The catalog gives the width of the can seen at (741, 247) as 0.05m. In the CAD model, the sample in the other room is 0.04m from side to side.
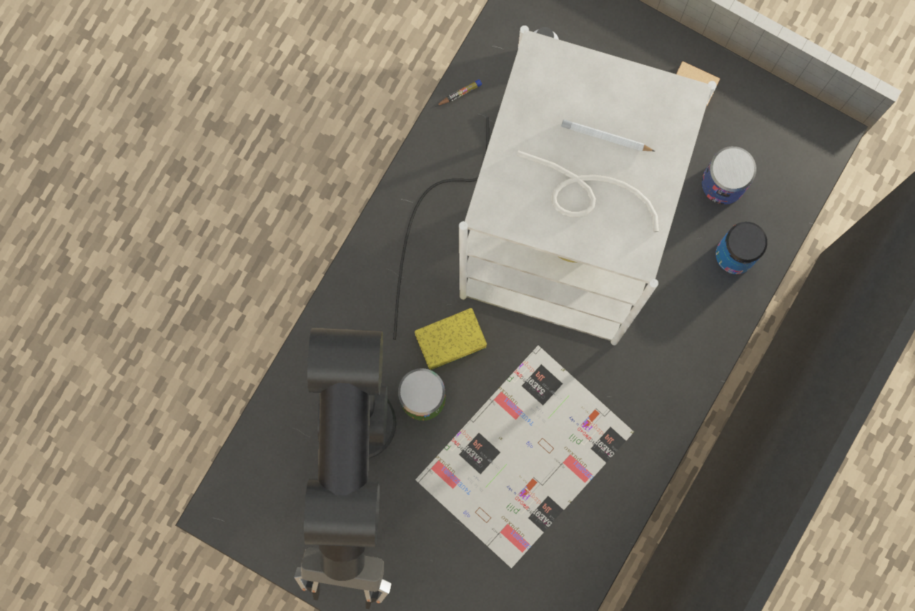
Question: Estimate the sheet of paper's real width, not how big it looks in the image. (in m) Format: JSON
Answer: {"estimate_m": 0.16}

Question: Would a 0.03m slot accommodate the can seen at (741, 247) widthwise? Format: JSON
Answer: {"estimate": false}

